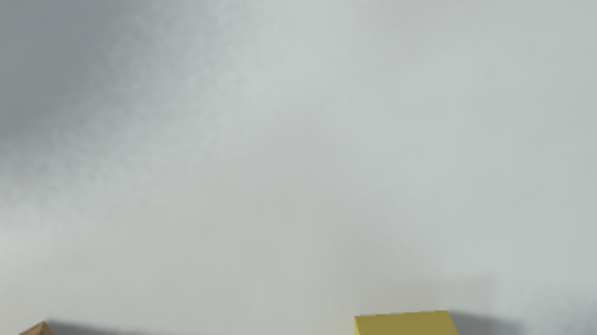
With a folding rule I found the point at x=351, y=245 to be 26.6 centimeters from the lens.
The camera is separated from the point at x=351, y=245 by 26.6 centimeters.
